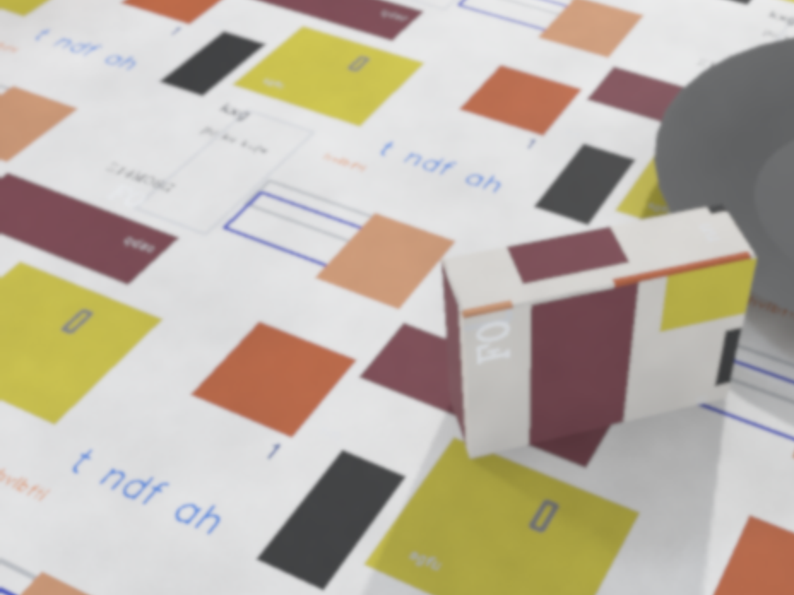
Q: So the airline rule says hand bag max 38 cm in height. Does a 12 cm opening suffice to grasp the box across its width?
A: Yes
